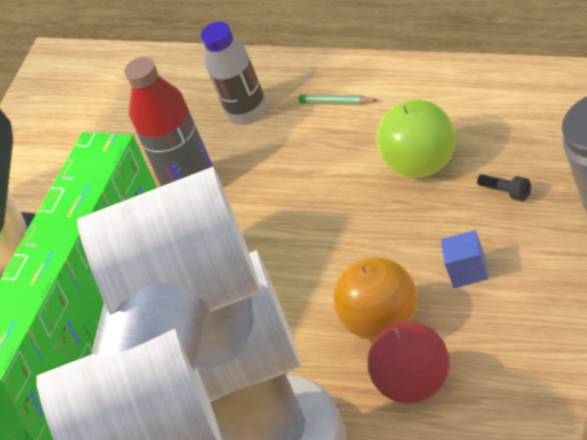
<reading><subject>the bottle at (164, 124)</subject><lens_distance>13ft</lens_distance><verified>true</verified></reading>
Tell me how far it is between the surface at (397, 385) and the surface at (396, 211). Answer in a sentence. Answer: The surface at (397, 385) and the surface at (396, 211) are 1.1ft apart.
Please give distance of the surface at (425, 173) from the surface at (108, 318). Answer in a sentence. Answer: In the real scene, the surface at (425, 173) and the surface at (108, 318) are separated by 2.4ft, point to point.
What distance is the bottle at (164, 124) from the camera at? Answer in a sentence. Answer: Measured from the camera, the bottle at (164, 124) is 13ft away.
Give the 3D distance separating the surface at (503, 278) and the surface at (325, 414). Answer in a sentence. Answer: Going straight from the surface at (503, 278) to the surface at (325, 414) covers 0.9ft.
